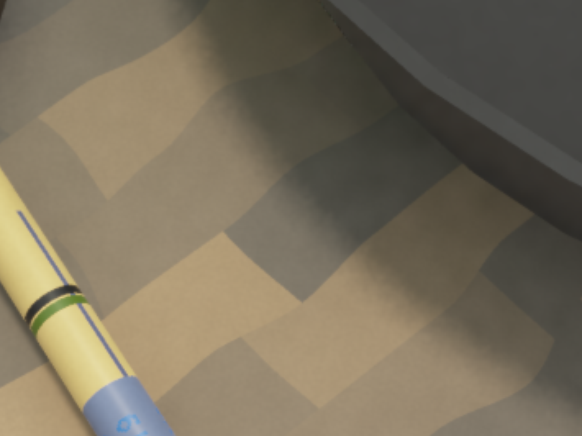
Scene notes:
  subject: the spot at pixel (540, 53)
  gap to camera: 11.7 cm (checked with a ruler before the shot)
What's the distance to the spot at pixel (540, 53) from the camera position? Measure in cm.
11.7 cm.
